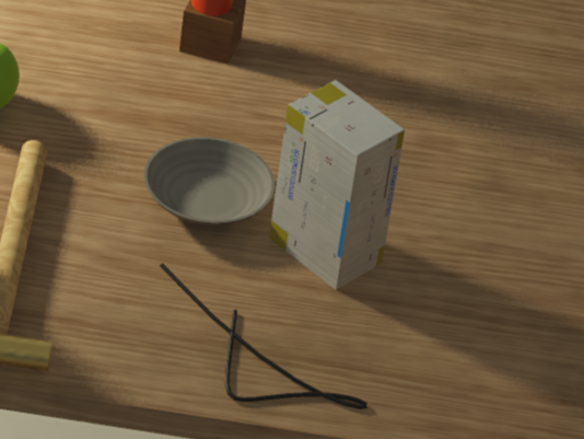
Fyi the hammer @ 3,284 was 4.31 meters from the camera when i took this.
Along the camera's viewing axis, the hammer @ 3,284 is 4.31 meters out.
